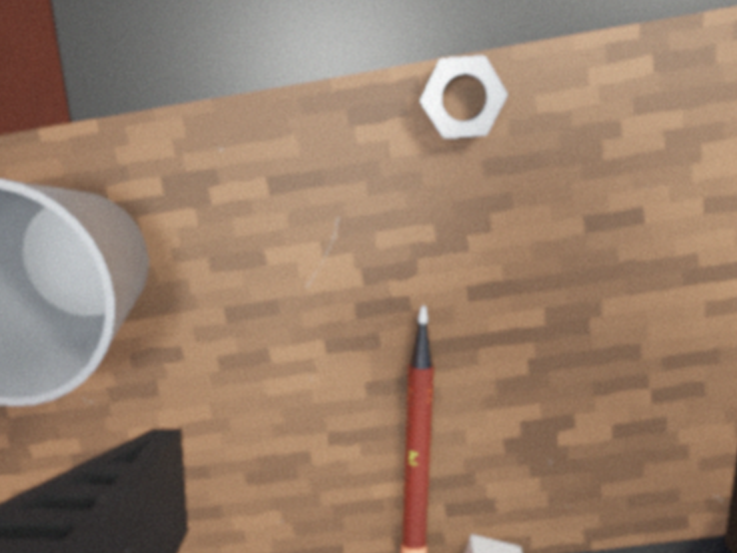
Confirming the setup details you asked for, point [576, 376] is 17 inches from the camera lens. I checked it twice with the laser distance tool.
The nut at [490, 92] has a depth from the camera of 15.1 inches.
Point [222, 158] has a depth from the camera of 16.4 inches.
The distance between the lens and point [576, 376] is 17 inches.
